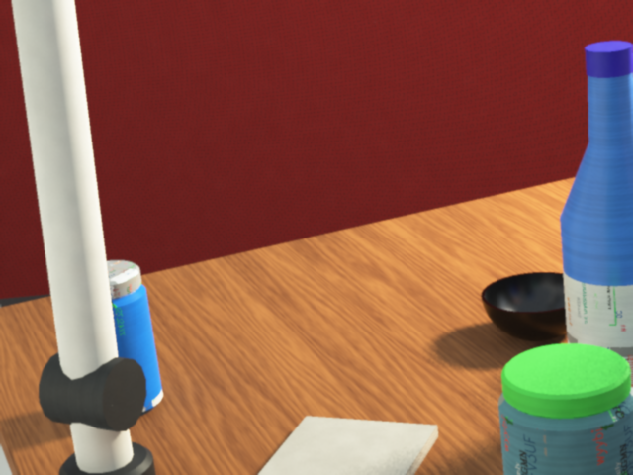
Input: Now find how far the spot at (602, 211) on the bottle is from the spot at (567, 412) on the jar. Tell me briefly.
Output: 187 millimetres or so.
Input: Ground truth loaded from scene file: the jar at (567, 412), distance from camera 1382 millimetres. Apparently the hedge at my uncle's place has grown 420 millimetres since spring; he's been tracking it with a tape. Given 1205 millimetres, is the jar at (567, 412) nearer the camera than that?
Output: No.
